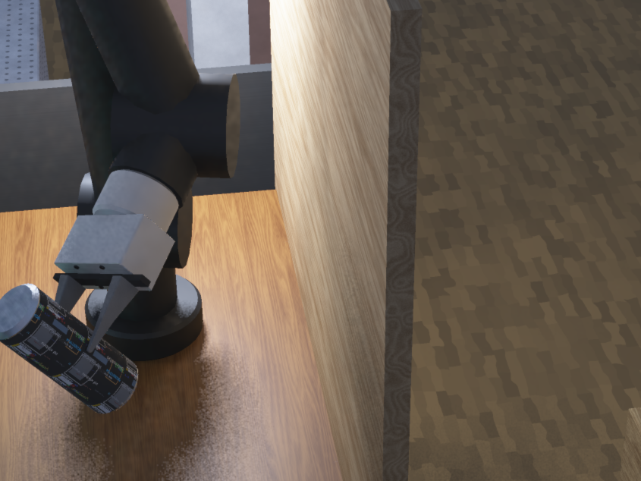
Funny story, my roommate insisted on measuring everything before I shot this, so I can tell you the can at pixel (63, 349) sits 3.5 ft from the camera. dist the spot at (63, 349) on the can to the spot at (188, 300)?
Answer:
1 ft
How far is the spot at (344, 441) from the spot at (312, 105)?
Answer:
0.8 ft
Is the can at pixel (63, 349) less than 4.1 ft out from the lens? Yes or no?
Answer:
yes
